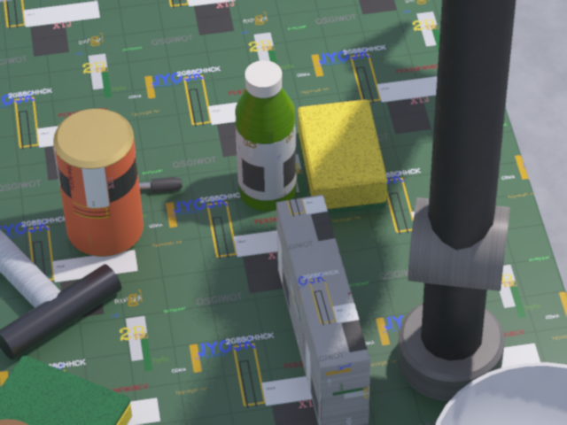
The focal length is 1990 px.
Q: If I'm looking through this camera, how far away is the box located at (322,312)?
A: about 5.1 ft
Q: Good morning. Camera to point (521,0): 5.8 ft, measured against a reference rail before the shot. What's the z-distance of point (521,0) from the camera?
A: 5.8 ft
